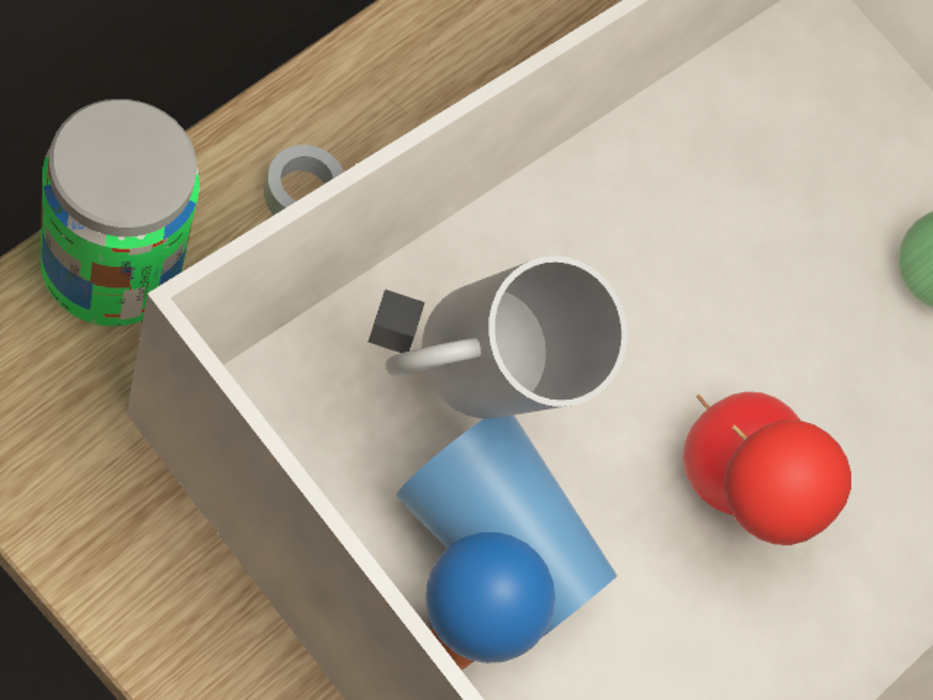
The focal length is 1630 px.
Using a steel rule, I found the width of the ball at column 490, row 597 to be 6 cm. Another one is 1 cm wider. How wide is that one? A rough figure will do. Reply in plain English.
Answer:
It works out to 7 cm.
